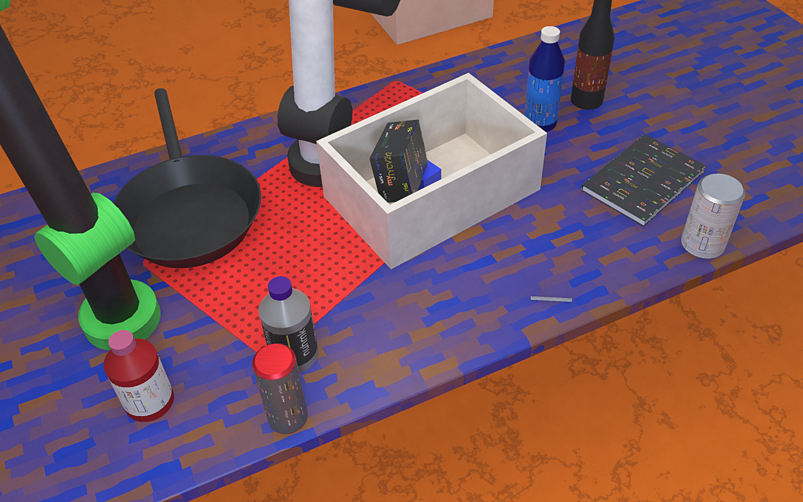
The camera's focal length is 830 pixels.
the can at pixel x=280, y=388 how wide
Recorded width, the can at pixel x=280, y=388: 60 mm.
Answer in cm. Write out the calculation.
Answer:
Physical size = 6.0 cm (as stated)
No estimate is needed, so the answer is 6.0 cm.
